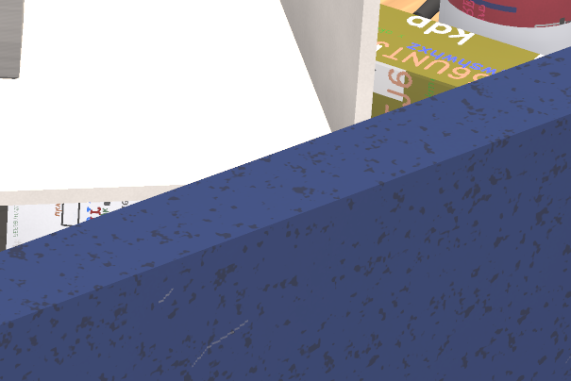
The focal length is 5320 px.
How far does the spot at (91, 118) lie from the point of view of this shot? 168.7 centimetres
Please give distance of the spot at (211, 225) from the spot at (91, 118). 72.7 centimetres
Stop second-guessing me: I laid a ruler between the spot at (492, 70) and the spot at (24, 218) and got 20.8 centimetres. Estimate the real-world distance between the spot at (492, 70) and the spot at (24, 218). 20.8 centimetres
